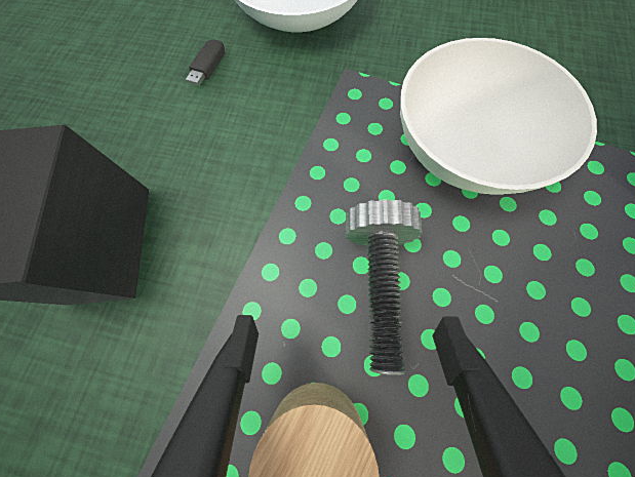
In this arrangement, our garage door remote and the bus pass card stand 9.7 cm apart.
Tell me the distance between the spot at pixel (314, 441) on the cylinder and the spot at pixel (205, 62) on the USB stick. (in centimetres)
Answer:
29.7
